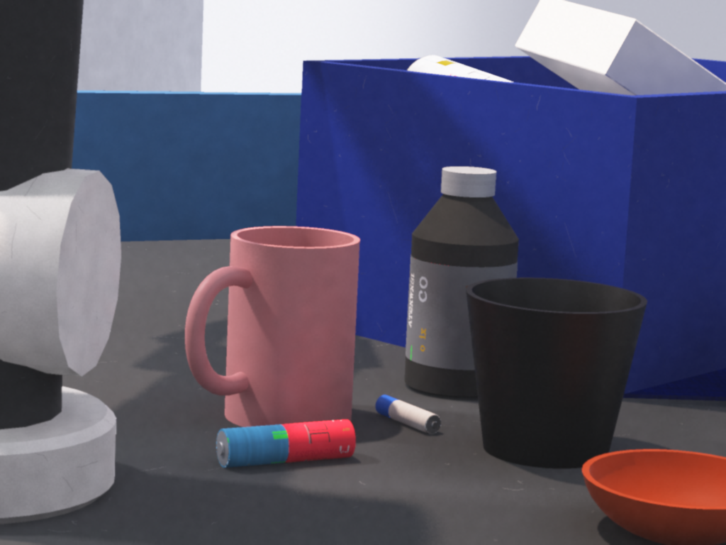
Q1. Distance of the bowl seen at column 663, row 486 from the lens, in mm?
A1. That's 803 millimetres.

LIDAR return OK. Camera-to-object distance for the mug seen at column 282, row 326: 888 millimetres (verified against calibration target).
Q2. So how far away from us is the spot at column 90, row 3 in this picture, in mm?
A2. The depth is 5537 millimetres.

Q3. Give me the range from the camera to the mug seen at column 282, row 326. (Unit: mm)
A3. The stated value is 888 millimetres.

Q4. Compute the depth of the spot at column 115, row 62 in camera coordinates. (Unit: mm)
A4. Depth: 5716 millimetres.

